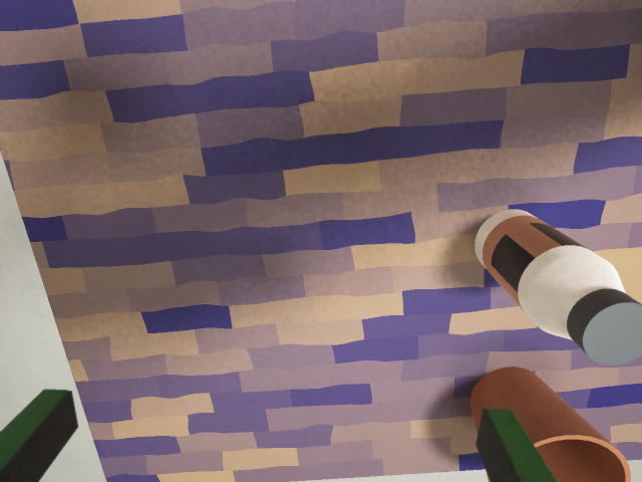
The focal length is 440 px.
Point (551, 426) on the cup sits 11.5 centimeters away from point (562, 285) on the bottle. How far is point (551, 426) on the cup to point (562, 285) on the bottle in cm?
I get 11.5 centimeters.

